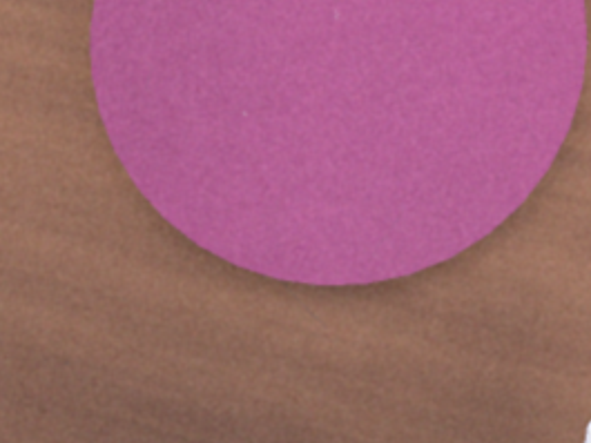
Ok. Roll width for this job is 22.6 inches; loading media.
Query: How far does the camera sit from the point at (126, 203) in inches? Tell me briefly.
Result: Close to 8.8 inches.
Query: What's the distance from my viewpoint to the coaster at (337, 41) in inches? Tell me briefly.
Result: The coaster at (337, 41) sits about 8.5 inches away.
